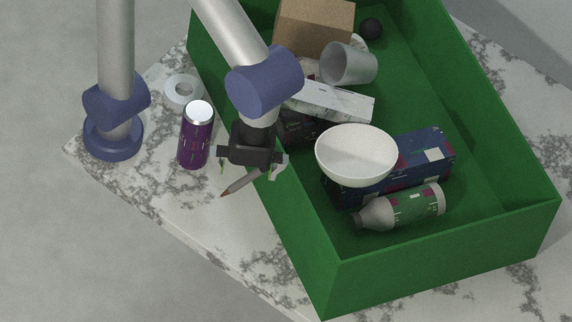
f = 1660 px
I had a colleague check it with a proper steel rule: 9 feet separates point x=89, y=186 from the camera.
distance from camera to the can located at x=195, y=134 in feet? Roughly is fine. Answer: ~7 feet
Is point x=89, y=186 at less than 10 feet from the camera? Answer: Yes
